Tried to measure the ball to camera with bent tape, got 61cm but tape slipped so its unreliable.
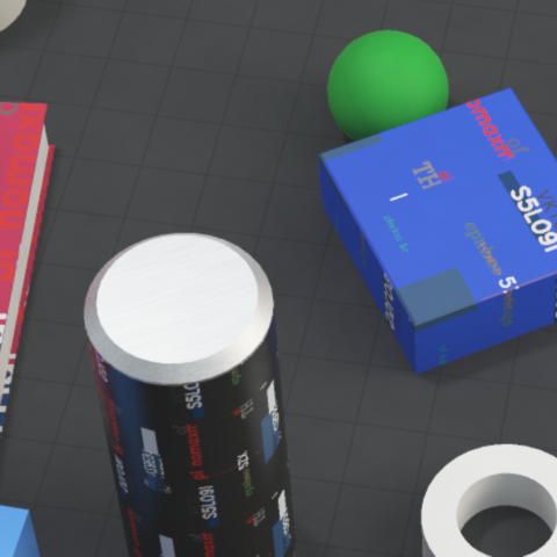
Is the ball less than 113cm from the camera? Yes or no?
yes
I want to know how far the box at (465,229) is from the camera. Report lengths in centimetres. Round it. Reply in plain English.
Roughly 90cm.
